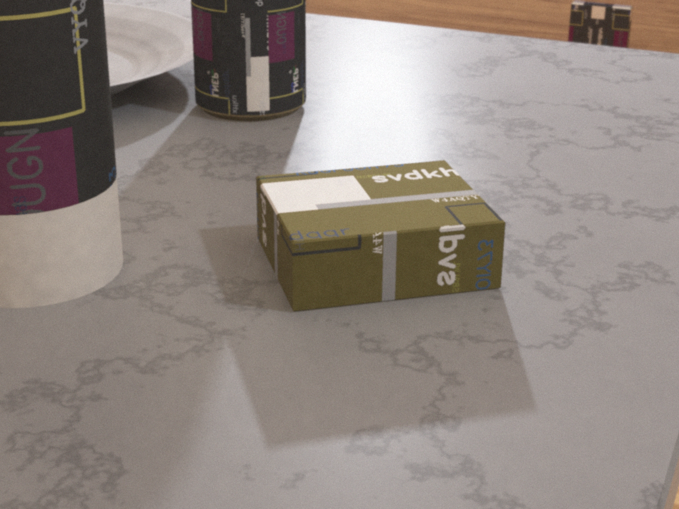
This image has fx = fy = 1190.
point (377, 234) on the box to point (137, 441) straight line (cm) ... 13.2
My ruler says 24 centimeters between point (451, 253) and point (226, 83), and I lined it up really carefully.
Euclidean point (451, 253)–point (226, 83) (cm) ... 24
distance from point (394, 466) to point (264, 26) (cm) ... 34.2
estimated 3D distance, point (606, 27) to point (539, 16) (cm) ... 76.2
